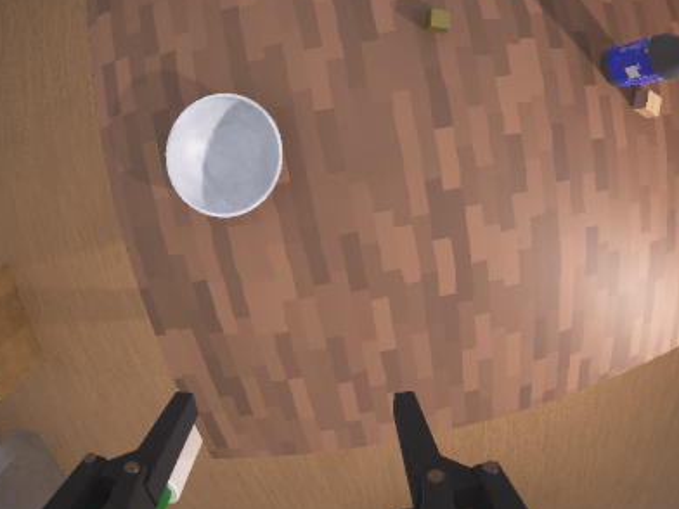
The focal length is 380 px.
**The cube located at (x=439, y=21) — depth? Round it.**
The distance from the camera to the cube located at (x=439, y=21) is 31 cm.

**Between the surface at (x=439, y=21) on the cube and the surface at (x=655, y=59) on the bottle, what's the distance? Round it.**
Measured in 3D, the distance from the surface at (x=439, y=21) on the cube to the surface at (x=655, y=59) on the bottle is 22 cm.

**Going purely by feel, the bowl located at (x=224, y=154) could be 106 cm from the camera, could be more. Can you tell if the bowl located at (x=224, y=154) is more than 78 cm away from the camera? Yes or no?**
no

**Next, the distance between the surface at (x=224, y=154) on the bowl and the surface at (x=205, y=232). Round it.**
The direct distance between the surface at (x=224, y=154) on the bowl and the surface at (x=205, y=232) works out to 9 cm.

